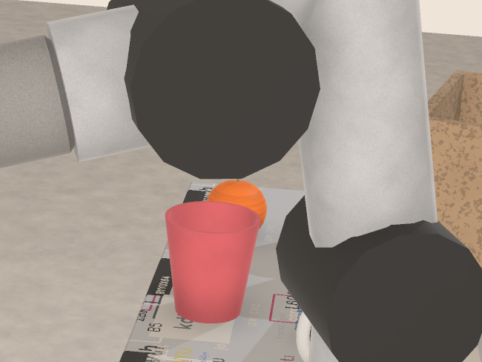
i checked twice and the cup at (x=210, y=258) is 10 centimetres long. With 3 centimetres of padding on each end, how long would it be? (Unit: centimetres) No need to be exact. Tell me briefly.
It works out to 16 centimetres.
